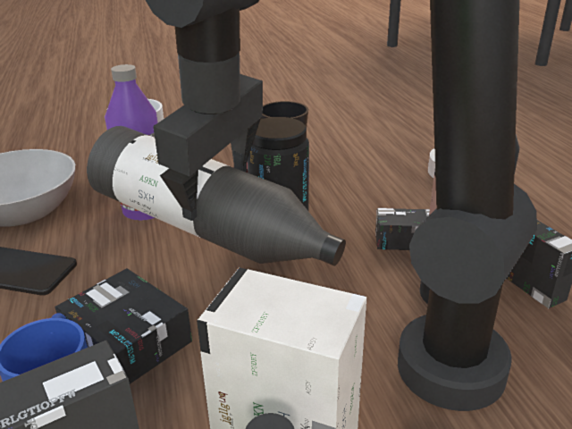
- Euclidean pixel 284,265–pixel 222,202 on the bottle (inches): 5.6
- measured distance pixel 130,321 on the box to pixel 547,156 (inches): 29
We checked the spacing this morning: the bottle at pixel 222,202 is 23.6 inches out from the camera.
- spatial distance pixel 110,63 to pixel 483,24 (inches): 48.7
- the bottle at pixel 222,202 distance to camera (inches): 23.6
